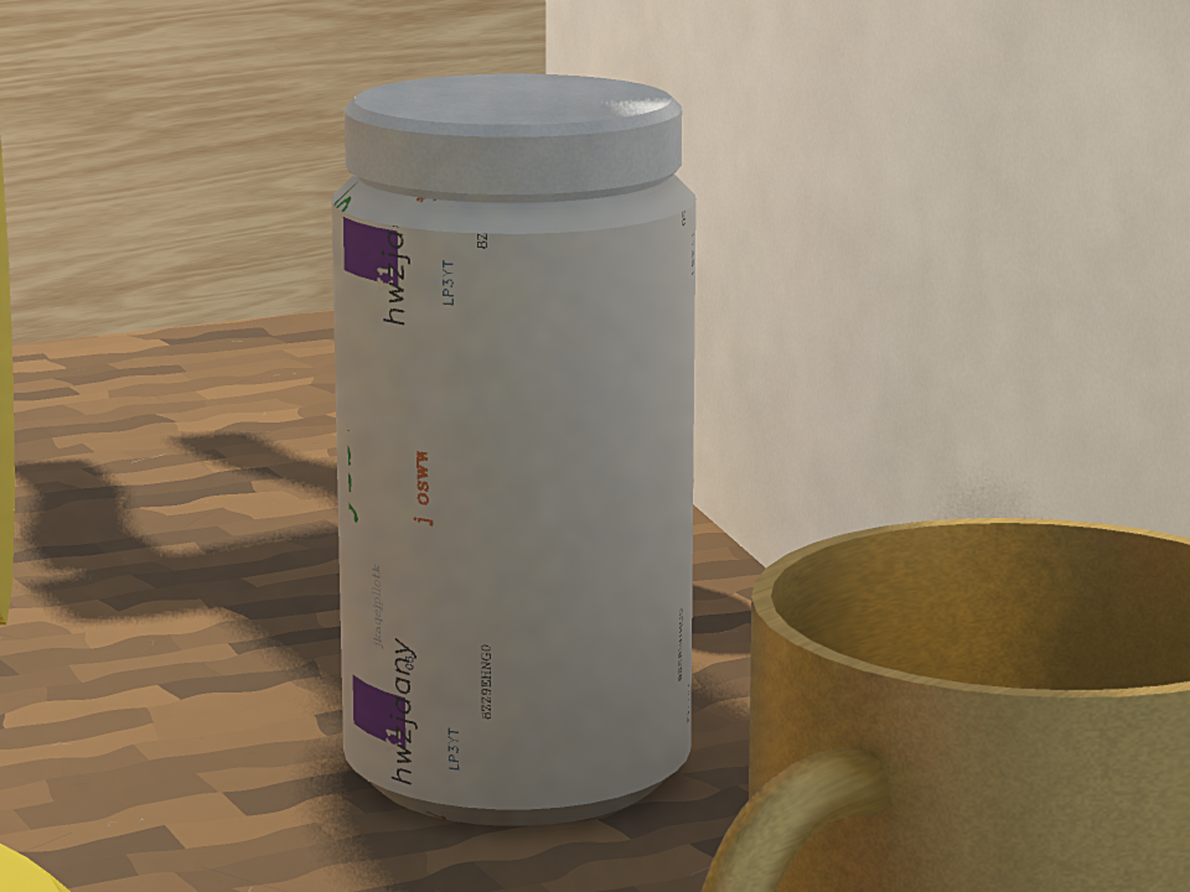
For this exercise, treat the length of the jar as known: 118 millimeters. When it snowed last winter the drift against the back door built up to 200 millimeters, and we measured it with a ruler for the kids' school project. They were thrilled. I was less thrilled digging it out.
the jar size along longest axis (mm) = 118
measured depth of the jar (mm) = 468
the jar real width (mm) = 55
